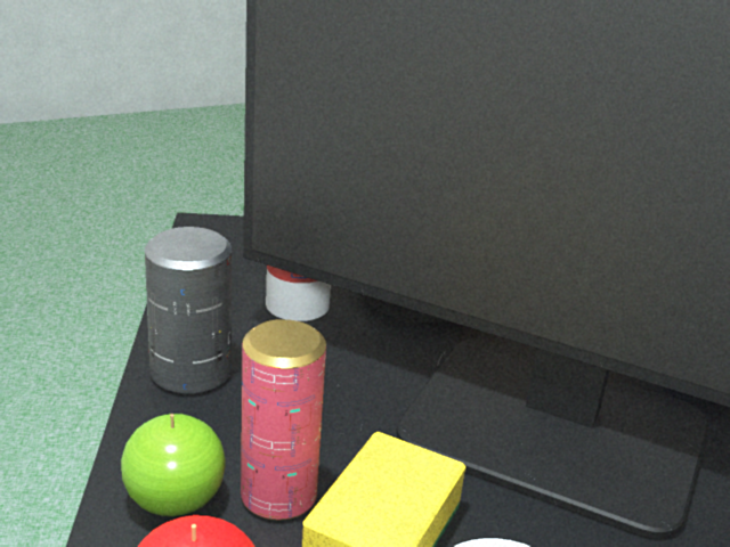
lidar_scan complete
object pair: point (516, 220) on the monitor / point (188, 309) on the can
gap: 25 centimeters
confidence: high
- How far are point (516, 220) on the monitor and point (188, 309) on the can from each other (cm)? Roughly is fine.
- 25 centimeters.
